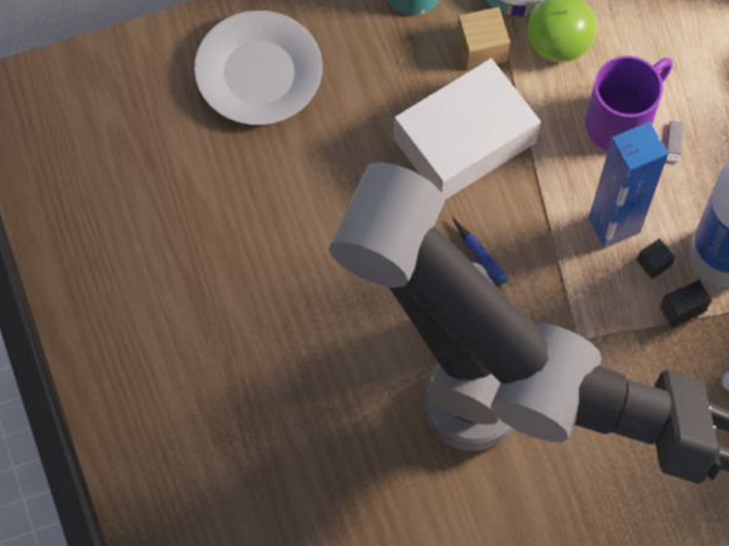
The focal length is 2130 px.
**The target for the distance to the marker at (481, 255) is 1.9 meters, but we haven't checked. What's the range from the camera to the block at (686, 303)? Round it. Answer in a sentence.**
The depth is 2.3 meters.

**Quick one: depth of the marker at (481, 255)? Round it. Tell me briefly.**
Close to 2.3 meters.

